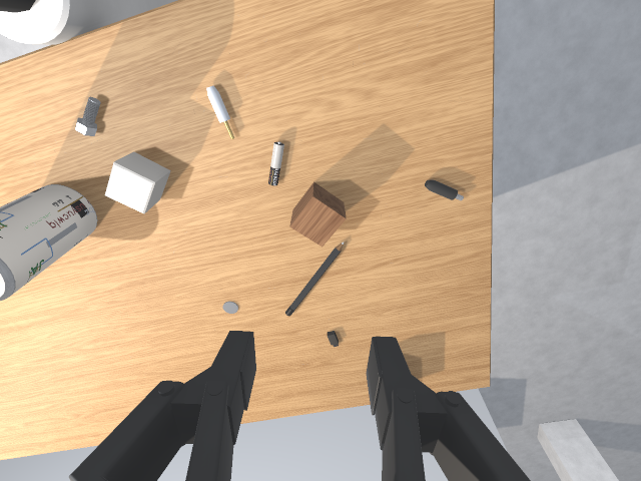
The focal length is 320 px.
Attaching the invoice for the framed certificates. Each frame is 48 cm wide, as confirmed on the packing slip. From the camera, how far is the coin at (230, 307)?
It's 43.2 cm away.

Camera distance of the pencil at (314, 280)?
Maybe 40 cm.

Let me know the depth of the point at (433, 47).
Approximately 28 cm.

